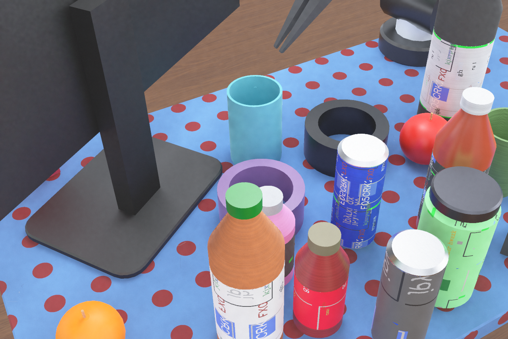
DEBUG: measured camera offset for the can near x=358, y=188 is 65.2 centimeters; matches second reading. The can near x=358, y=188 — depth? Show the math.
Distance from the camera = 65.2 cm (given)
So the depth is 65.2 cm.
